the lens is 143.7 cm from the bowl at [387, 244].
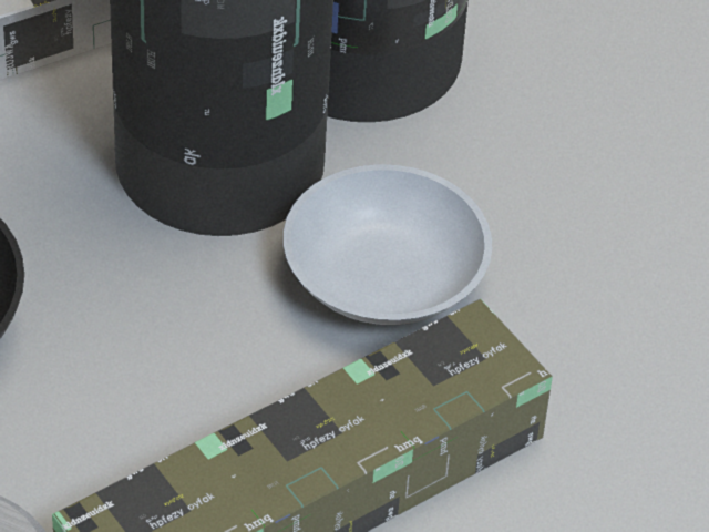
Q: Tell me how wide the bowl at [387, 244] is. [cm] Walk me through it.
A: Depth = 143.7 cm (from the question)
Opposite edges: (284, 244), (491, 244)
Size in the image = 491 - 284 = 207 px
Focal length: about 2720 px
True size = depth * size in the image / focal length = 143.7 * 207 / 2720 = 10.9 cm
